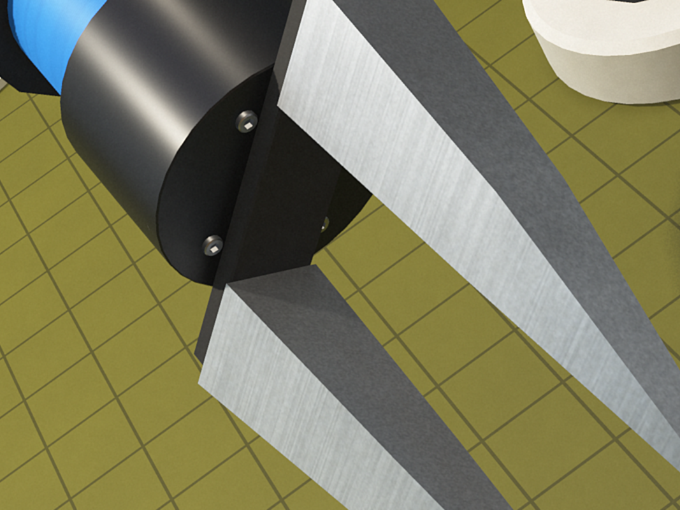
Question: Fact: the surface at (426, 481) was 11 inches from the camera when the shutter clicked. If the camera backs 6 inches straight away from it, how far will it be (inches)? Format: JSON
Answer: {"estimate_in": 17}

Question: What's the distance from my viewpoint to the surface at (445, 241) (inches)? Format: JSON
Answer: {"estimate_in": 10.3}

